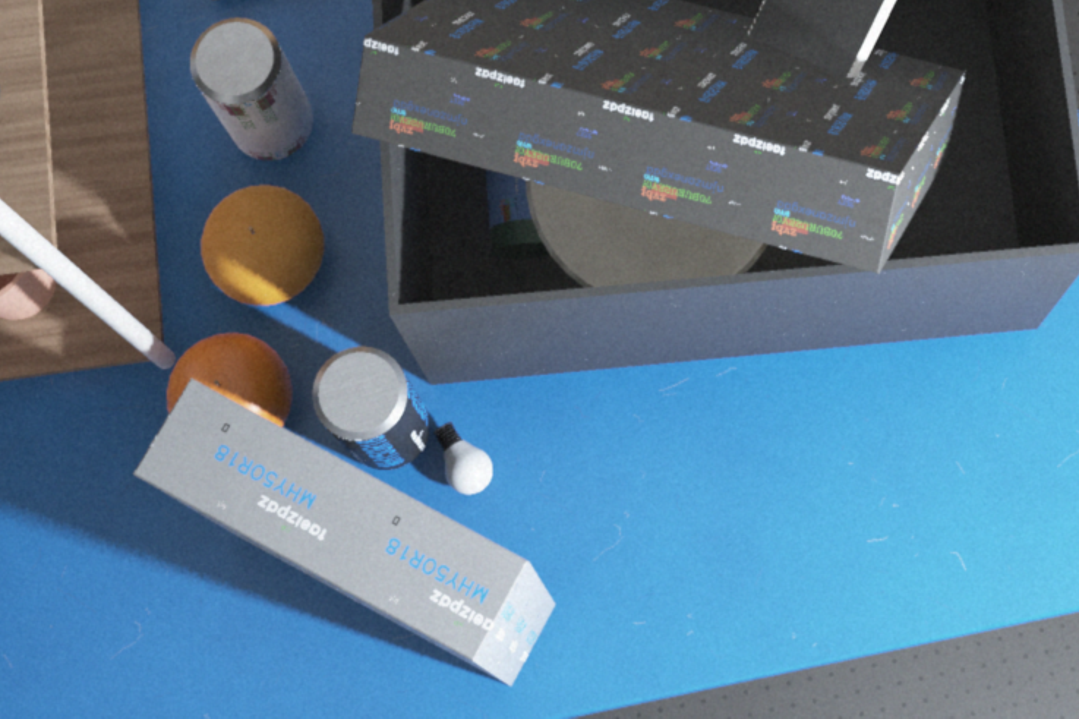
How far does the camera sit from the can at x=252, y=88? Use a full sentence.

The depth of the can at x=252, y=88 is 1.35 m.

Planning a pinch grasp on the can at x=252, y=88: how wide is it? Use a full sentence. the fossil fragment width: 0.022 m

The physical width of the can at x=252, y=88 comes out to 0.05 m.

